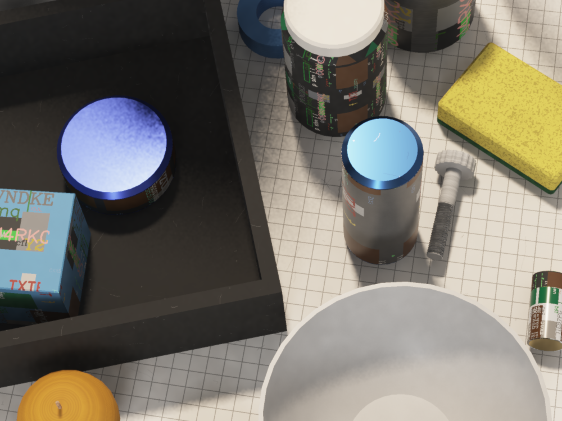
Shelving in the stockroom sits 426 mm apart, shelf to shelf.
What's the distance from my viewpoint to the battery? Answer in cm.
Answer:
Maybe 106.9 centimeters.
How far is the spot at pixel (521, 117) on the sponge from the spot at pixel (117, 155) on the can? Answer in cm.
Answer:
It comes to 29.2 centimeters.
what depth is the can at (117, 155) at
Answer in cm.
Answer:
Around 113.4 centimeters.
